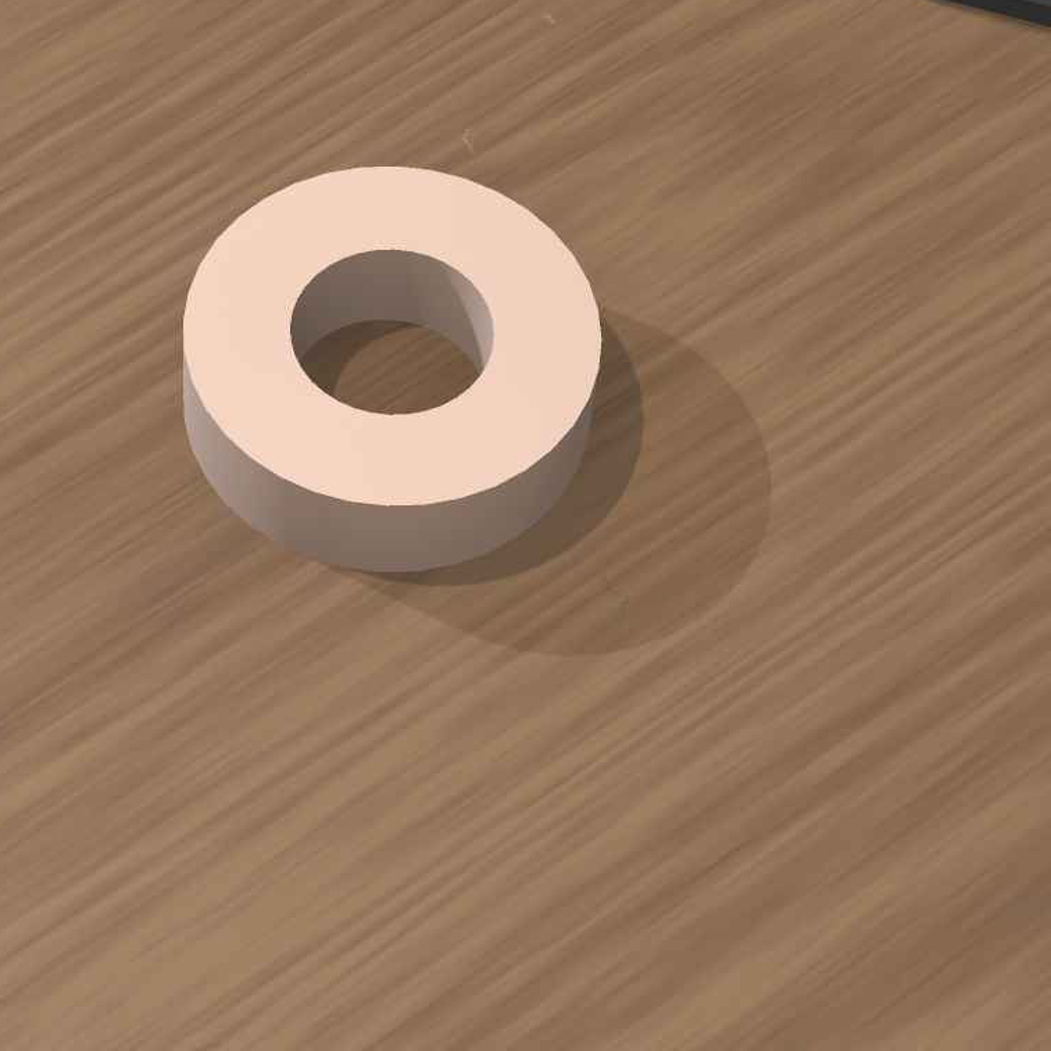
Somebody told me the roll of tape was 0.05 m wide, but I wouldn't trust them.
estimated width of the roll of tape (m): 0.06
